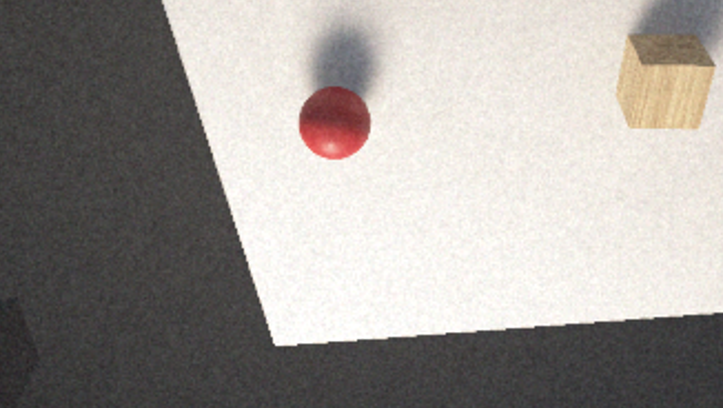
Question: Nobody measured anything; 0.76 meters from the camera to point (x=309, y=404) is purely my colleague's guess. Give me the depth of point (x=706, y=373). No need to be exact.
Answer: It's 1.59 meters away.

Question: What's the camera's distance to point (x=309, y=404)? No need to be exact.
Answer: Roughly 1.72 meters from the viewpoint.

